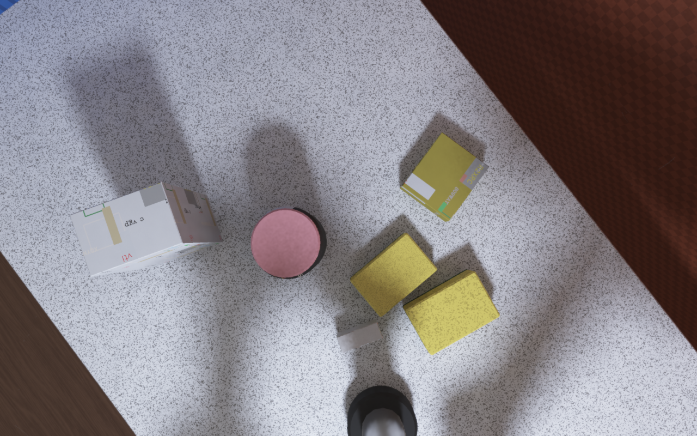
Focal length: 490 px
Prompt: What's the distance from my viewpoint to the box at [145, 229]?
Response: 19.2 inches.

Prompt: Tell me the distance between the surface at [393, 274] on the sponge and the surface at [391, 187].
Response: 4.5 inches.

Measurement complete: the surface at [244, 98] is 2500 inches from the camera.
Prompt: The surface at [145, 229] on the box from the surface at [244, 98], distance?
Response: 9.6 inches.

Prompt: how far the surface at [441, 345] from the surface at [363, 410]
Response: 4.9 inches.

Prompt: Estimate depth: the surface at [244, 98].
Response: It looks closer to 25.8 inches, so I'd double-check that 2500 inches.

